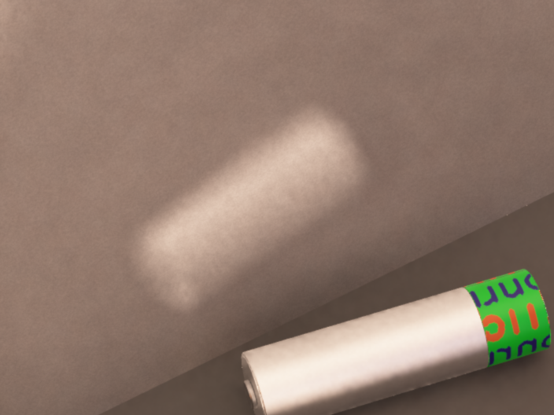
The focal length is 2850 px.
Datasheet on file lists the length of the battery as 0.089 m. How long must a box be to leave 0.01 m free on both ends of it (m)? 0.109
